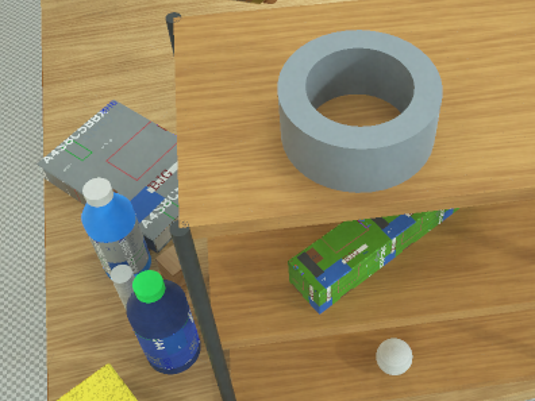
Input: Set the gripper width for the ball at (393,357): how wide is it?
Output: About 38 mm
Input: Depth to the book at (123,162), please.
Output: About 986 mm
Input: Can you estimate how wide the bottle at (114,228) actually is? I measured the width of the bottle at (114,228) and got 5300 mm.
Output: Roughly 54 mm. The 5300 mm figure must have the wrong number or unit.
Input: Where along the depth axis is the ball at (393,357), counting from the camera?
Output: About 798 mm
